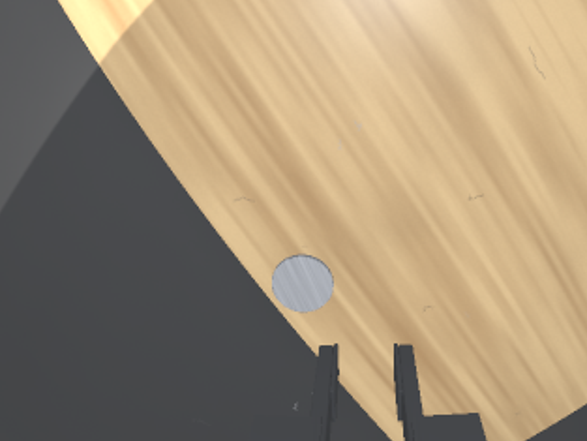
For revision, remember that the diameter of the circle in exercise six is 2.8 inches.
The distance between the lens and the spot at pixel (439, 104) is 5.9 inches.
